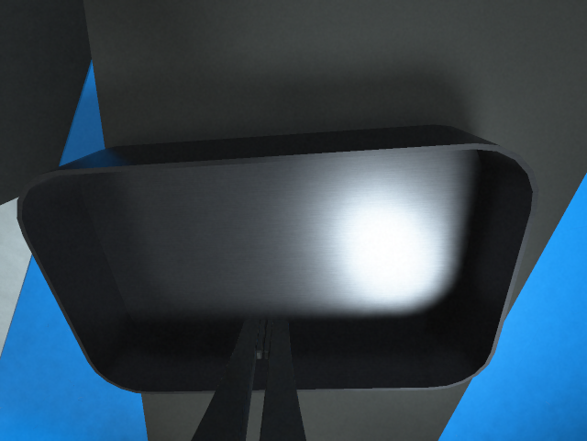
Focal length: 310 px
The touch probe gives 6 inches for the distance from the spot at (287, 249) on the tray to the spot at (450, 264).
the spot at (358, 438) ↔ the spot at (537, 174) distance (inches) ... 15
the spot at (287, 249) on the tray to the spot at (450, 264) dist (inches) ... 6
